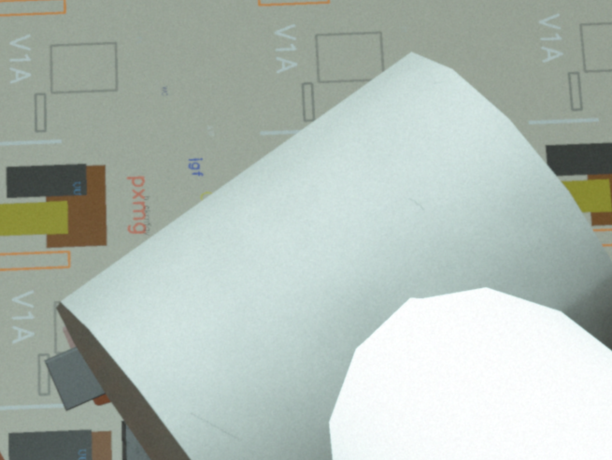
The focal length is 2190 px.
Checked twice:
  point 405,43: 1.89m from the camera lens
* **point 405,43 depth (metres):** 1.89
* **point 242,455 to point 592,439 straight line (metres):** 0.07
